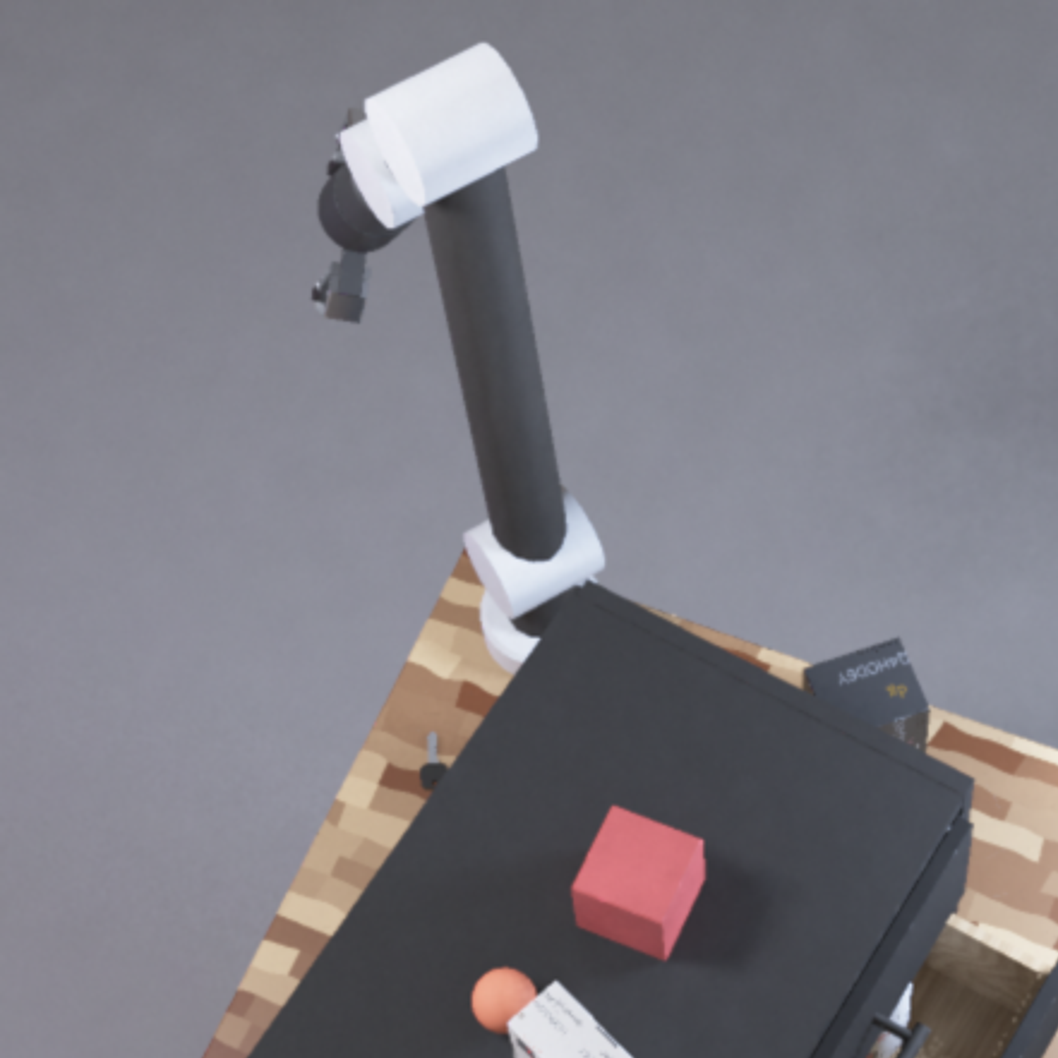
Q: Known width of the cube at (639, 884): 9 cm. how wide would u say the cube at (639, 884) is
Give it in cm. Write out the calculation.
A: Real span = 9.0 cm, as given
No estimate is needed, so the answer is 9.0 cm.
